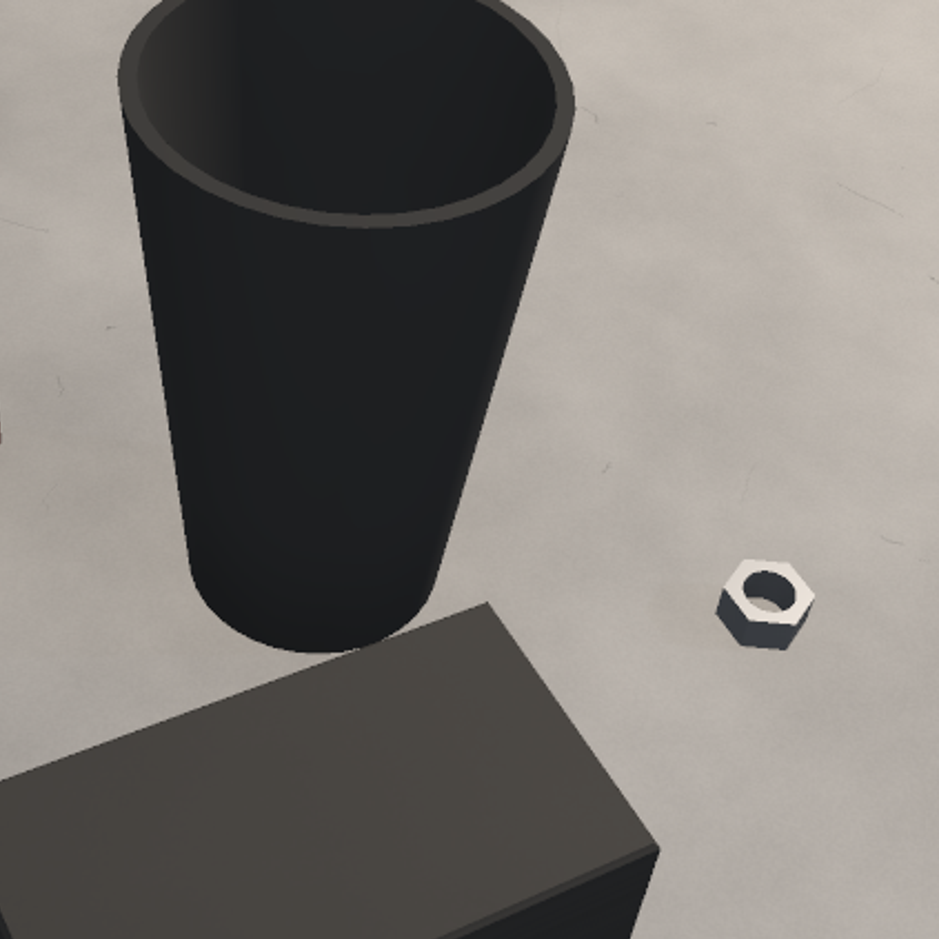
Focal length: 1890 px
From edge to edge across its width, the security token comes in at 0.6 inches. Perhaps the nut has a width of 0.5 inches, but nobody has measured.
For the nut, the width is 0.7 inches.
